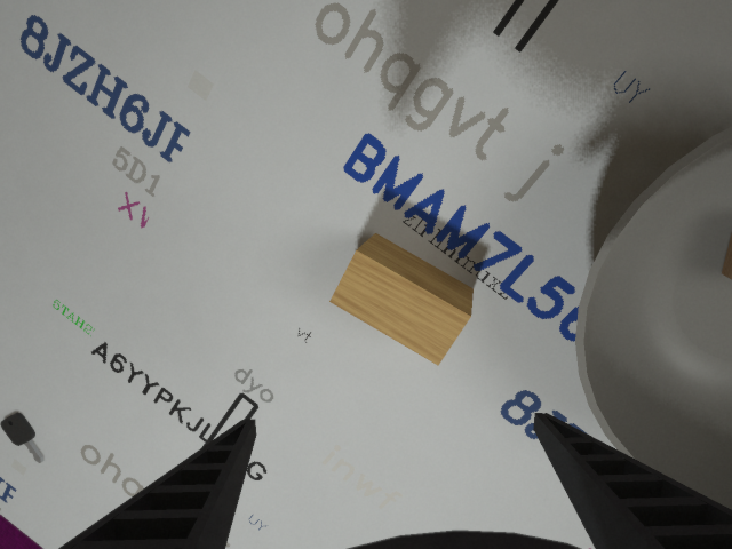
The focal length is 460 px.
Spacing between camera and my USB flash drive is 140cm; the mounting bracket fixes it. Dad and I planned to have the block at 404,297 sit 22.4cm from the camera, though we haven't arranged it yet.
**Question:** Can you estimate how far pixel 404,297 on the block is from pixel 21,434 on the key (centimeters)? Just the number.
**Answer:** 32

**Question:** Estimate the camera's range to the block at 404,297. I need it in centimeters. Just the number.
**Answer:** 20.1

